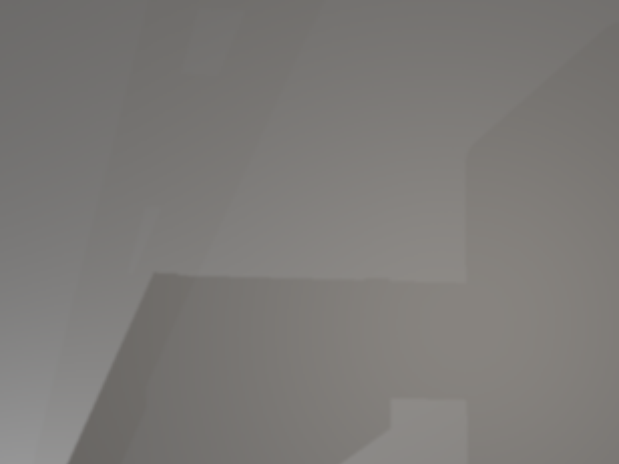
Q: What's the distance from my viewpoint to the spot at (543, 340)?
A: Roughly 142 millimeters.
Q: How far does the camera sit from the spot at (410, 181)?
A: The depth is 145 millimeters.
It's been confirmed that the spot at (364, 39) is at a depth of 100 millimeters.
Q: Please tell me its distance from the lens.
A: It's 100 millimeters away.
